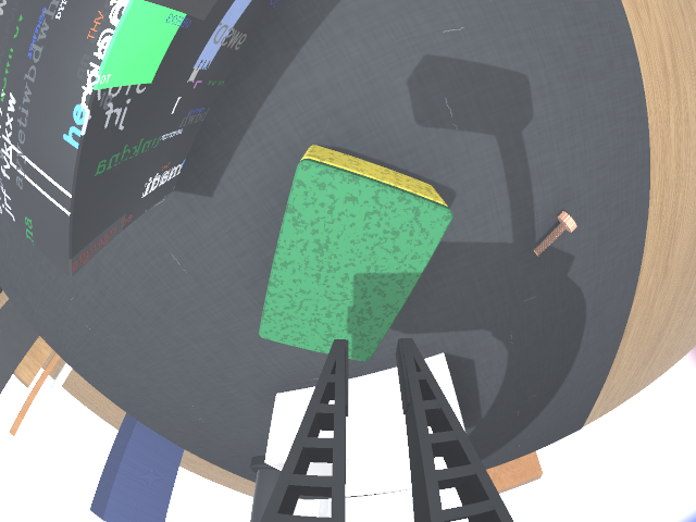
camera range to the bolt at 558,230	155 mm.
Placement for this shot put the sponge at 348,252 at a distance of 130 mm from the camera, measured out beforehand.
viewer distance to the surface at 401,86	121 mm.
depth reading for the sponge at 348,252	130 mm.
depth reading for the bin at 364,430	198 mm.
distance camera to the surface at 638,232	160 mm.
